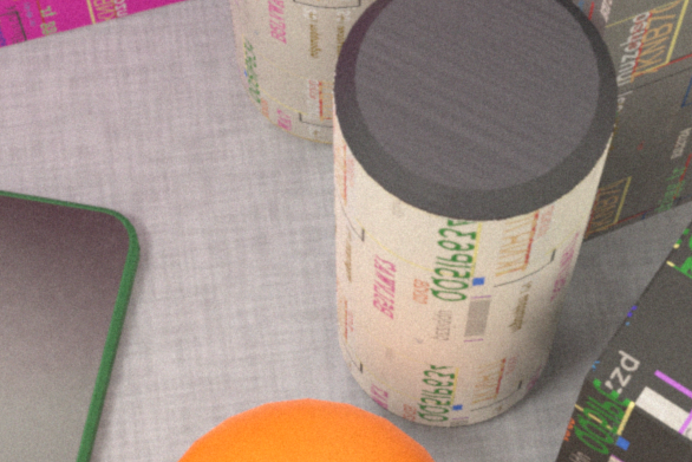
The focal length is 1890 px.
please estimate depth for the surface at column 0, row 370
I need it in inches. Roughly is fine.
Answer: ~18 in
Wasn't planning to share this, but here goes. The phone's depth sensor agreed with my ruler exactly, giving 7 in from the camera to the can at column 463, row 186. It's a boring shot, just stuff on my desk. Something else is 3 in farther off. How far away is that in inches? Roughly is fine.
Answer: 10 in
